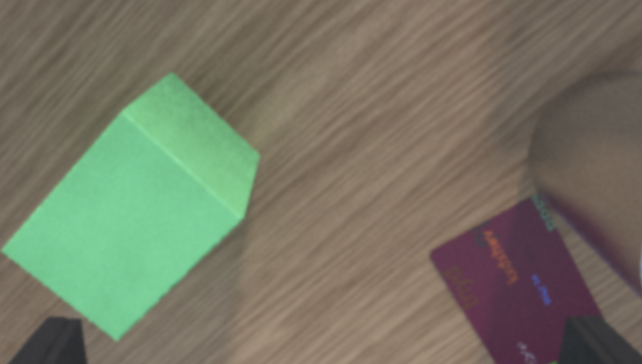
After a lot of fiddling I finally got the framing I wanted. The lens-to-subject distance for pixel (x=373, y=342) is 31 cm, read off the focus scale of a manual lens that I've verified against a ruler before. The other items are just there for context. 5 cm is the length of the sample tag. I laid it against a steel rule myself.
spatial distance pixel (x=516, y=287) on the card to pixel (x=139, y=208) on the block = 18 cm
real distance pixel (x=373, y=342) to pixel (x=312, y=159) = 10 cm
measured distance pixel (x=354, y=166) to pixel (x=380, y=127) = 2 cm
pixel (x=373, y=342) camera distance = 31 cm
